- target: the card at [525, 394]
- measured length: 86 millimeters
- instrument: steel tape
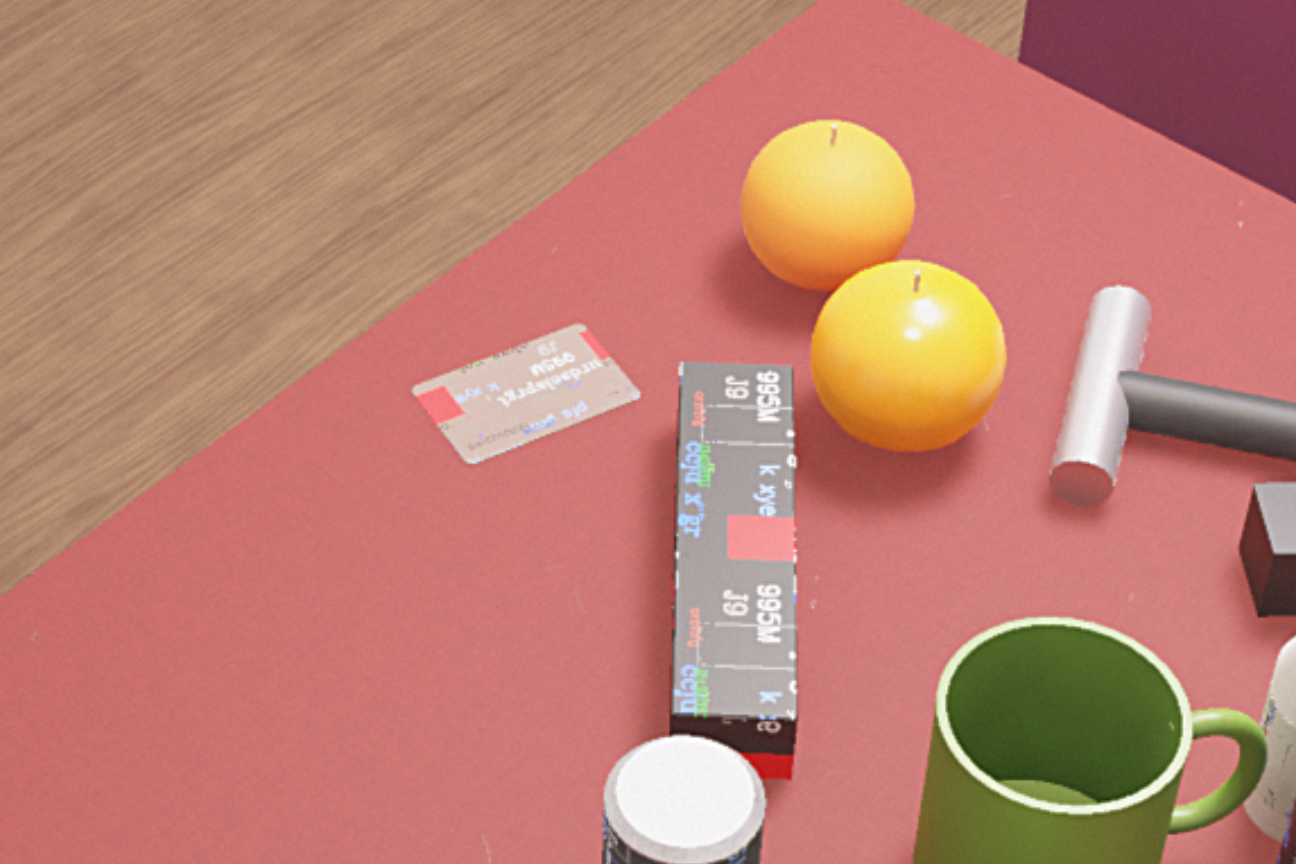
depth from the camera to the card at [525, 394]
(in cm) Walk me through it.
Real size ≈ 8.6 cm (given)
Edge pixels: (438, 427), (611, 359)
Size in the image = √((611 − 438)² + (427 − 359)²) = 186 px
Focal length ≈ 3020 px
Distance from the camera = focal length × real size / size in the image = 3020 × 8.6 / 186 = 139.6 cm
